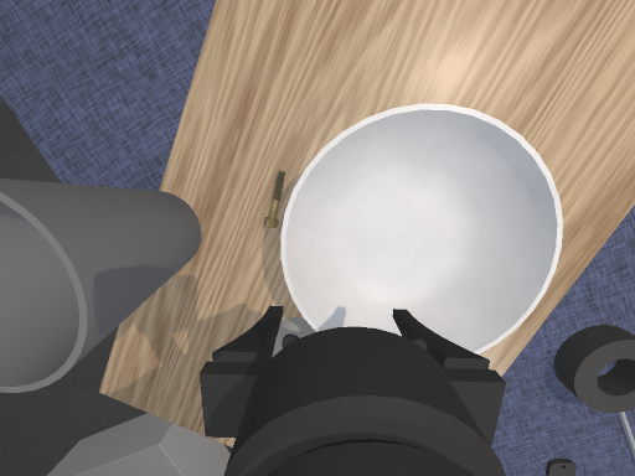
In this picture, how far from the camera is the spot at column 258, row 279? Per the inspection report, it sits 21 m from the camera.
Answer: 21 m can't be right. It looks like about 21.4 cm.
